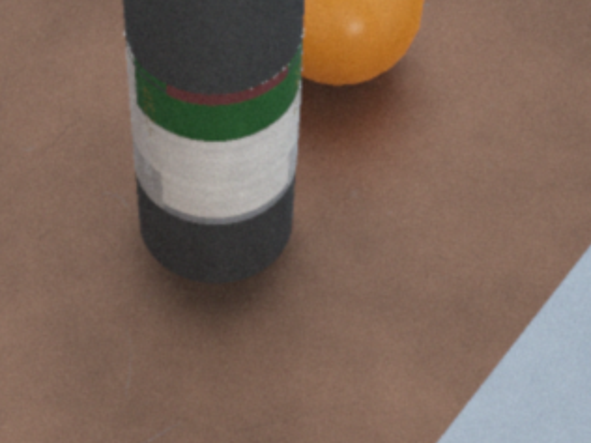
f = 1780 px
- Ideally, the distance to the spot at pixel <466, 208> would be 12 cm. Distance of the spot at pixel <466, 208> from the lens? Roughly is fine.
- Approximately 70 cm.
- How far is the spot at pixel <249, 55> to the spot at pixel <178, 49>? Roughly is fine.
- roughly 2 cm
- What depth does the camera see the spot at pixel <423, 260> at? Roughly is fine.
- Depth: 69 cm.
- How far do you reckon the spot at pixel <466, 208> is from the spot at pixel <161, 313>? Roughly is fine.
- ~13 cm
